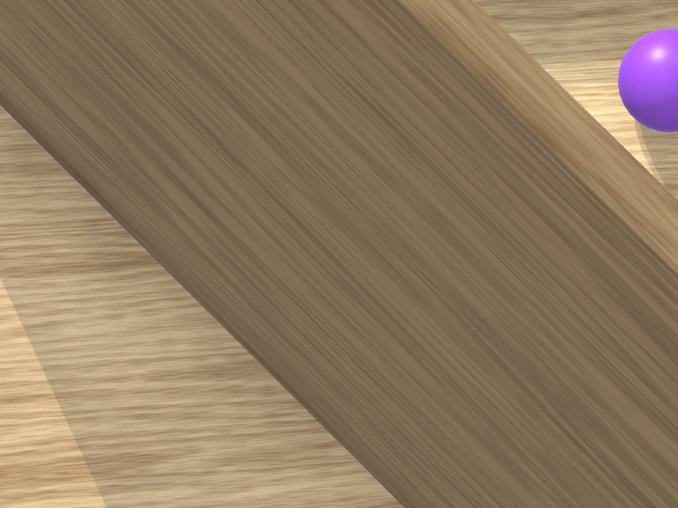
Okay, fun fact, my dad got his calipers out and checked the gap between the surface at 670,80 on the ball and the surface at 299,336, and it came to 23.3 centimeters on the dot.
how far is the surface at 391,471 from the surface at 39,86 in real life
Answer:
roughly 23.2 centimeters
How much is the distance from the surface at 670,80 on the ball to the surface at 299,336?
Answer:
23.3 centimeters
